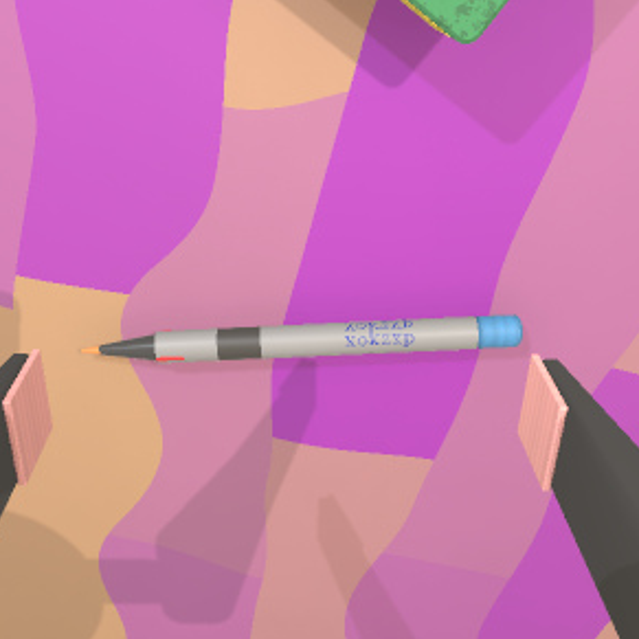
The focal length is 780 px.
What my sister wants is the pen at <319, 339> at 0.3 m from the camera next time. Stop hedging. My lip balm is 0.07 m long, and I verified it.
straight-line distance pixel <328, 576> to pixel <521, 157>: 0.15 m.
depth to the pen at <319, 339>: 0.22 m.
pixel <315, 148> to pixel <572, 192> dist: 0.07 m.
